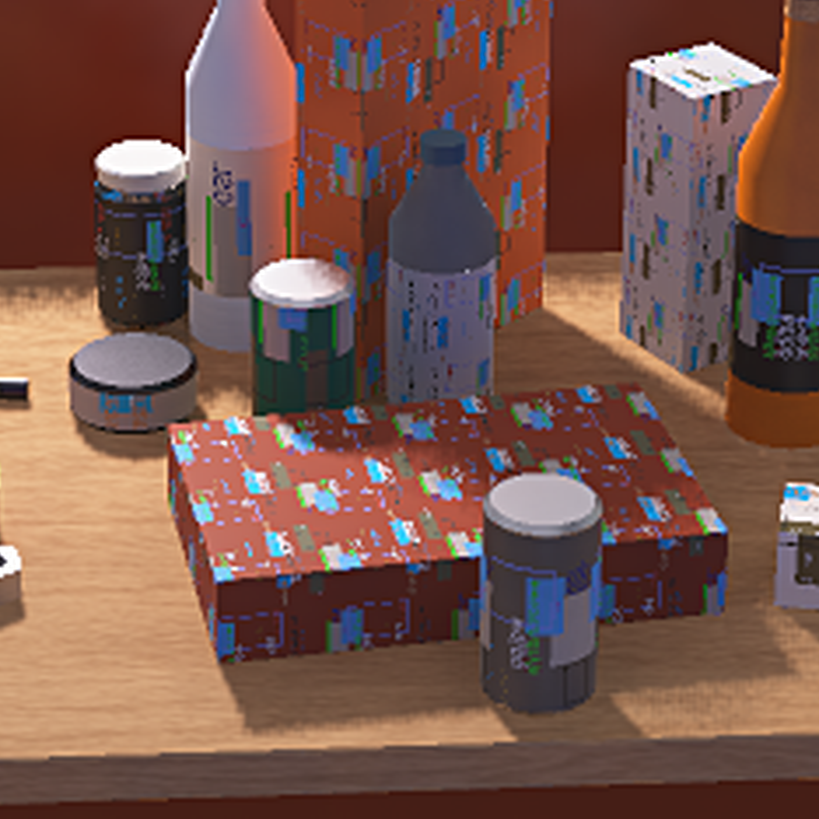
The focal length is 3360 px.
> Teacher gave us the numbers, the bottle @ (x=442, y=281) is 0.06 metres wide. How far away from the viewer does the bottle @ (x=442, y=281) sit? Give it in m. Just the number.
1.91
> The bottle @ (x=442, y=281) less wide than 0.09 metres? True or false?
true
